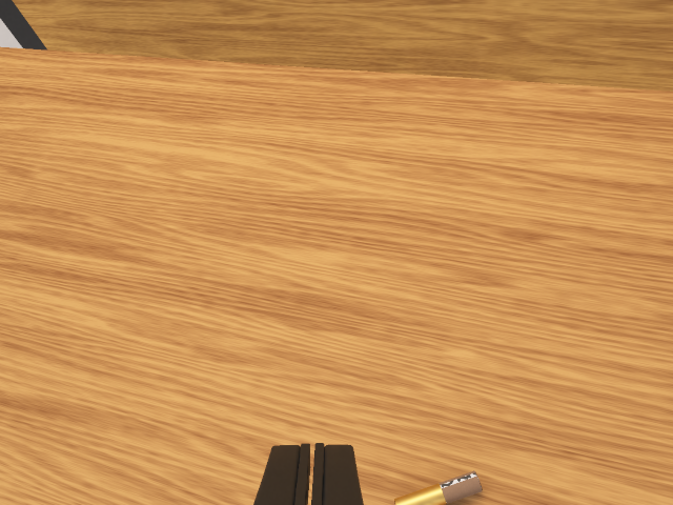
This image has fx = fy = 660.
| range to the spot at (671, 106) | 44.1 cm. |
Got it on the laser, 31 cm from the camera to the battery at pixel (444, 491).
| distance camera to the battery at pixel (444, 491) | 31 cm. |
